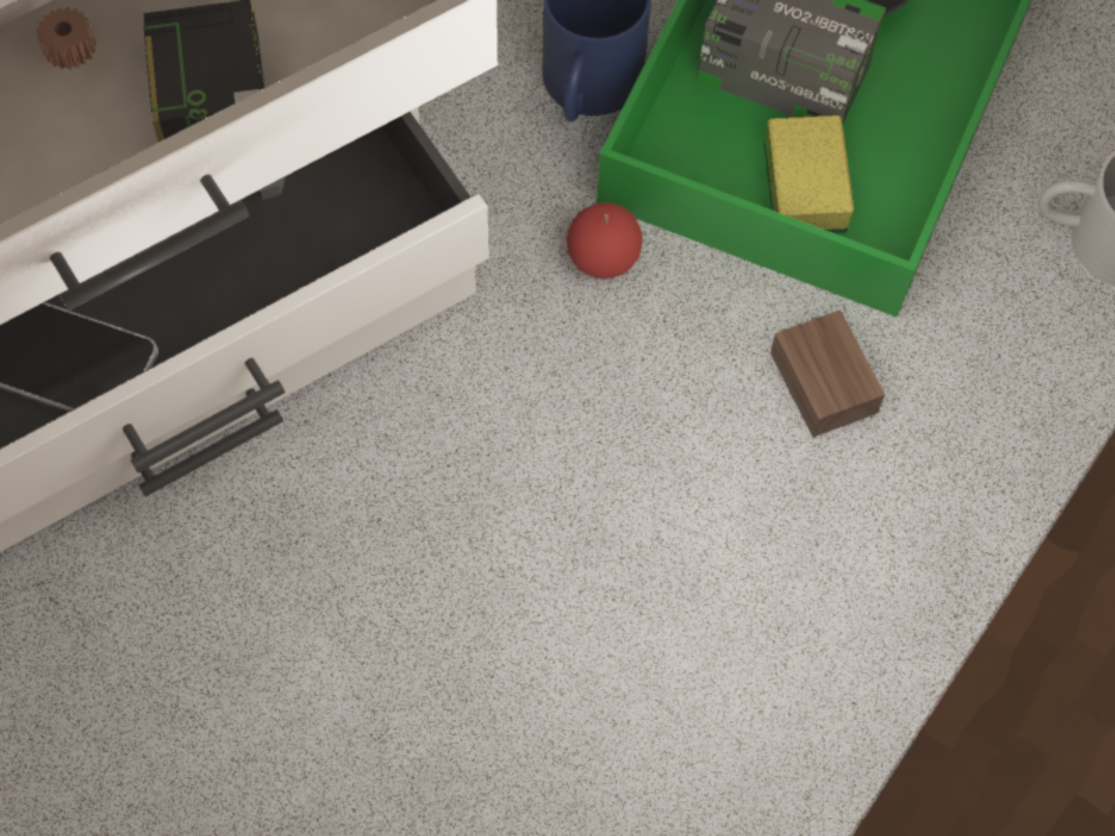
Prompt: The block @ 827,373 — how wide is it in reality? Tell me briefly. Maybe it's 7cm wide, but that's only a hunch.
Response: Looks like 6cm.

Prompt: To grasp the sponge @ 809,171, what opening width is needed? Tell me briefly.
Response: I'd put it at 6cm.

